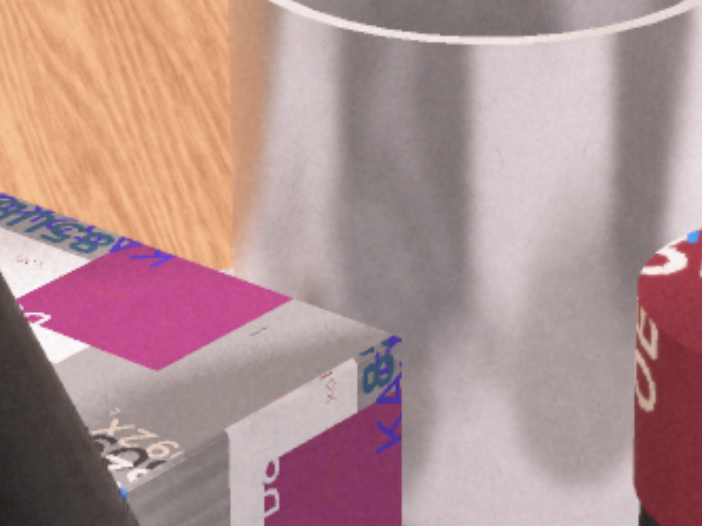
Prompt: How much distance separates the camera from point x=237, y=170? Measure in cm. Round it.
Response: 77 centimeters

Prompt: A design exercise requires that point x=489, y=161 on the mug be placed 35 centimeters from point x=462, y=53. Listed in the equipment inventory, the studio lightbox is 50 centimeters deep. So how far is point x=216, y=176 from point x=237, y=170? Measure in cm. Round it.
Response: 201 centimeters

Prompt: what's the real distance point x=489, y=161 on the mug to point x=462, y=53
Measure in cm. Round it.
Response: 2 centimeters

